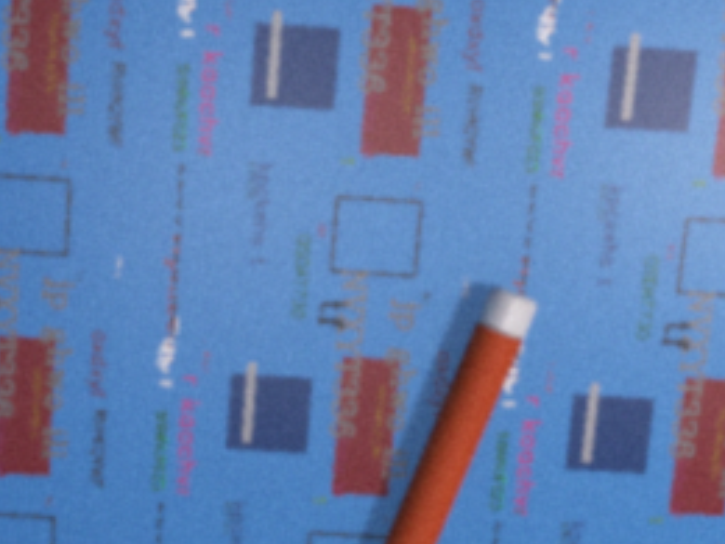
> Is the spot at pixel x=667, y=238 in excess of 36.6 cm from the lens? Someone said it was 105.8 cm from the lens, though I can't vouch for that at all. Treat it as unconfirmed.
nope
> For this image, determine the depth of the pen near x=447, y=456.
about 22.9 cm
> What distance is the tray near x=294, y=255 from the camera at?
about 22.7 cm
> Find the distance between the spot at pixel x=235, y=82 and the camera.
about 21.9 cm
